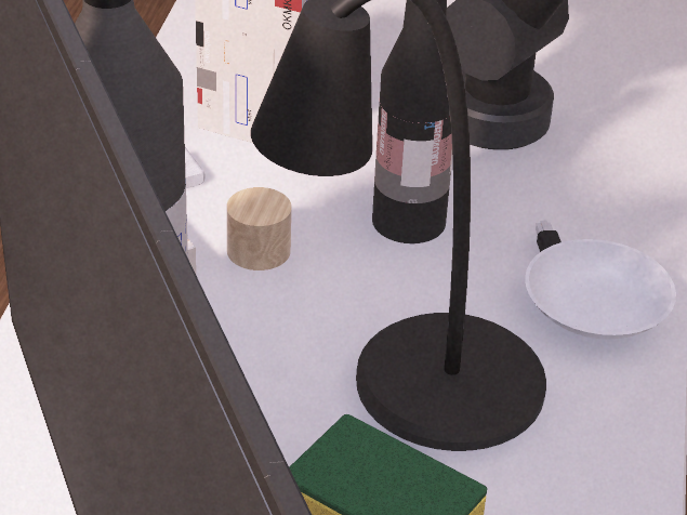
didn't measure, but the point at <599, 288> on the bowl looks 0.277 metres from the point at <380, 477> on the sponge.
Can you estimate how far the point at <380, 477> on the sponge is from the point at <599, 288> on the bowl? 0.29 metres
